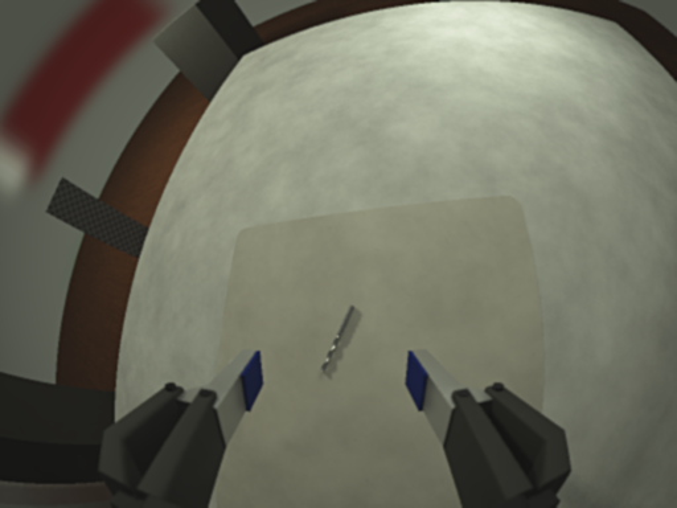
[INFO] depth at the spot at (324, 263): 8.6 inches
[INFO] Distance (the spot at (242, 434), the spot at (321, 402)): 3.5 inches
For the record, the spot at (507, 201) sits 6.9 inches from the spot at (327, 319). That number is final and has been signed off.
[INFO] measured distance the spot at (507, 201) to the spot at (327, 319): 6.9 inches
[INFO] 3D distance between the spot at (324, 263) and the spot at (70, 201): 68.5 inches
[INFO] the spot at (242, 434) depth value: 7.5 inches
